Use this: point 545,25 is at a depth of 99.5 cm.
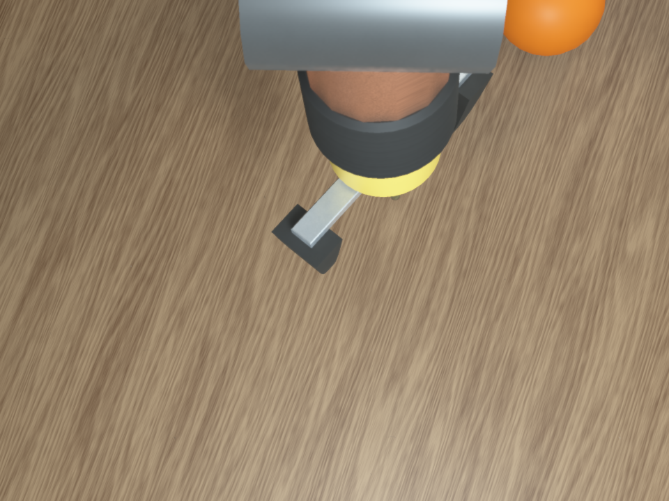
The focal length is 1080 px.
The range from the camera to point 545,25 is 99.5 cm.
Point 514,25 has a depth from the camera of 101 cm.
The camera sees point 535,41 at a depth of 101.2 cm.
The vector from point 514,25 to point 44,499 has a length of 62 cm.
